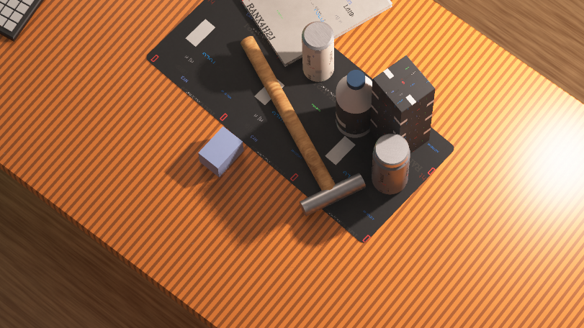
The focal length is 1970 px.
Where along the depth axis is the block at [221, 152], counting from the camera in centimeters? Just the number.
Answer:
324
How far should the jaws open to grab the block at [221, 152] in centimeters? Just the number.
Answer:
7
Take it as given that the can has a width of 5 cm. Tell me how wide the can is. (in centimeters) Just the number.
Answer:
5
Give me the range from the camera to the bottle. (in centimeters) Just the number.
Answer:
312
